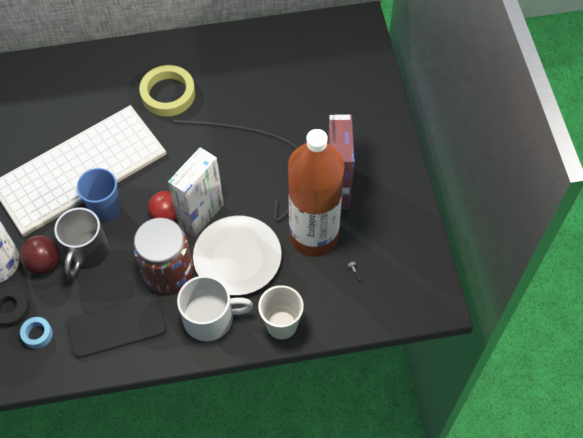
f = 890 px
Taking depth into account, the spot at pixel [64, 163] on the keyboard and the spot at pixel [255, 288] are 44 centimeters apart.
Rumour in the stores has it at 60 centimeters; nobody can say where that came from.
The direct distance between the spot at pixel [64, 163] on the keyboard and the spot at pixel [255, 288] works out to 44 centimeters.
